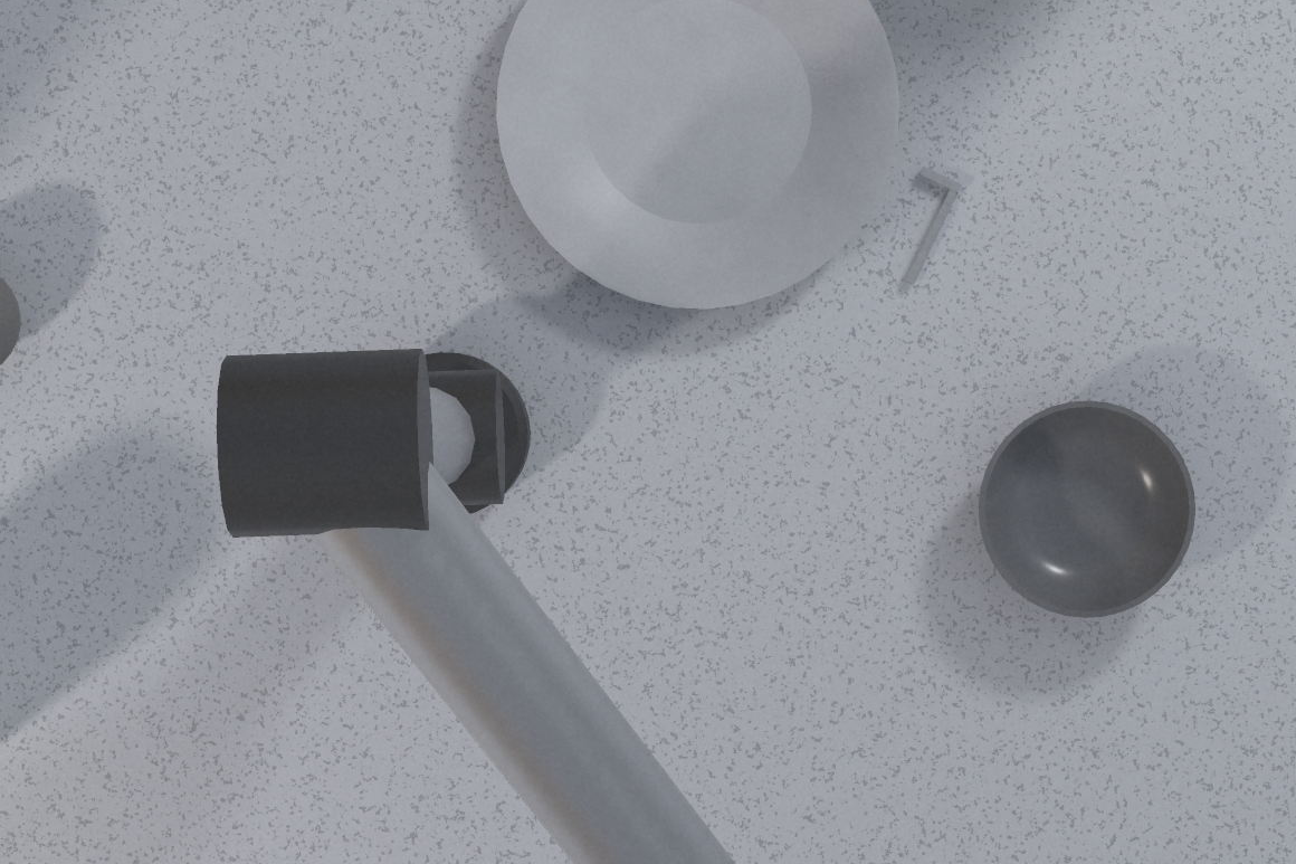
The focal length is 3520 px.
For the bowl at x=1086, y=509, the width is 0.1m.
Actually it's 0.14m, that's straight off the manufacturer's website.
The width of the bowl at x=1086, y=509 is 0.14m.
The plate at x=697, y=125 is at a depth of 2.31m.
